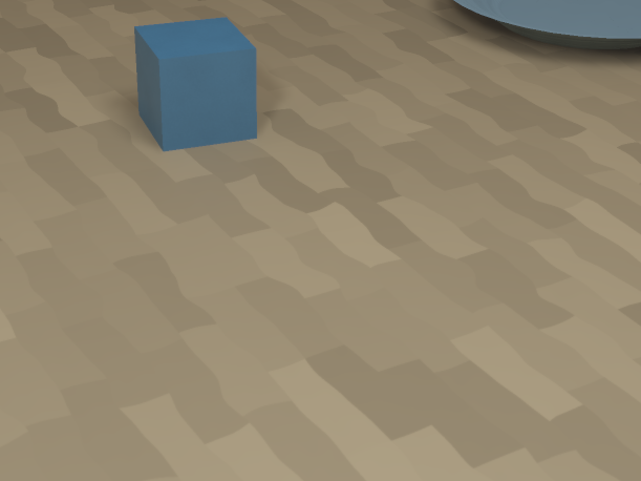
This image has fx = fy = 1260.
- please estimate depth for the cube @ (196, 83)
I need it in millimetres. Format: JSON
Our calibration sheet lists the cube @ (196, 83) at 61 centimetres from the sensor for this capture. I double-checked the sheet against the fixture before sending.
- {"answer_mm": 610}
